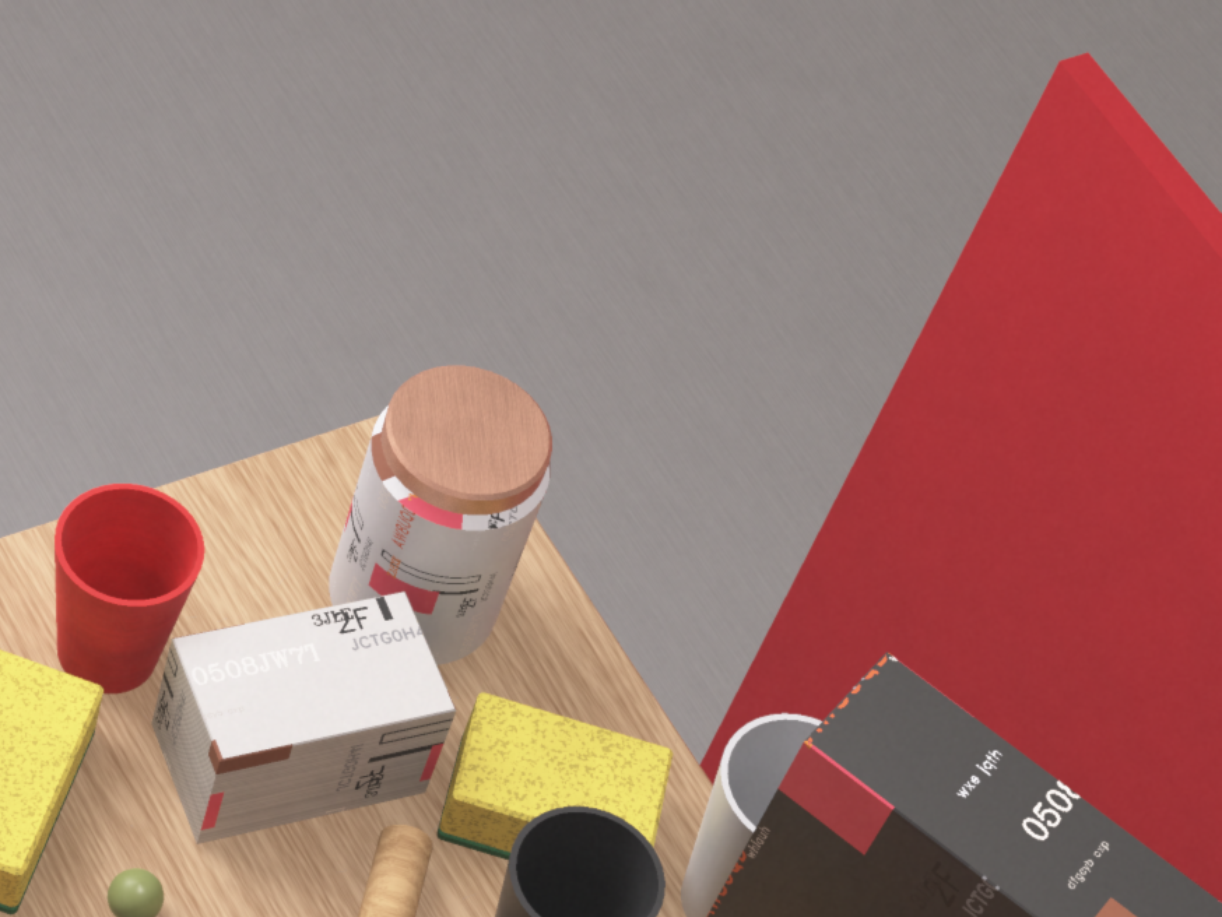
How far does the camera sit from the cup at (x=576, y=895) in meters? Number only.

1.39

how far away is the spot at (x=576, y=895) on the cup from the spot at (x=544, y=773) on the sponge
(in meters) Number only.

0.07

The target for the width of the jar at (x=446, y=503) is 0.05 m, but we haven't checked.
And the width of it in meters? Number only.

0.08

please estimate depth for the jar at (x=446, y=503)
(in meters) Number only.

1.4

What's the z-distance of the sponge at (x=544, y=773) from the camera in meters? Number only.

1.44

